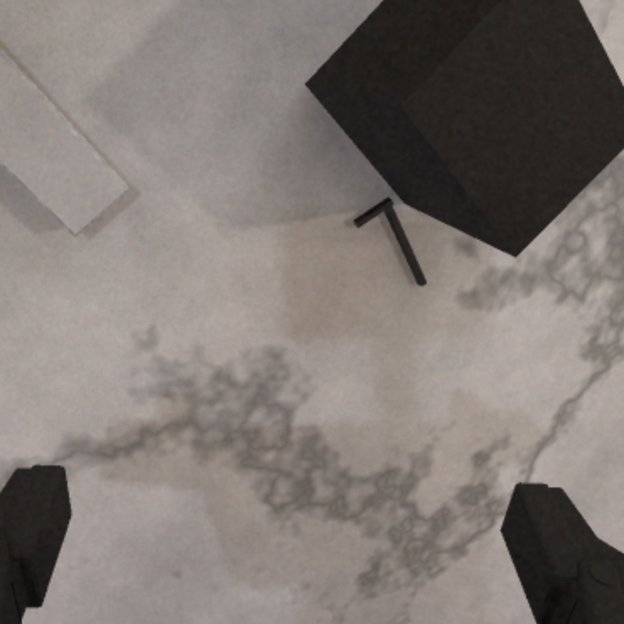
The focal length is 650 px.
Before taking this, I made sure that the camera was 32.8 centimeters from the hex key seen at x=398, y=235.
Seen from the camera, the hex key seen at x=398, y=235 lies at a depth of 32.8 centimeters.
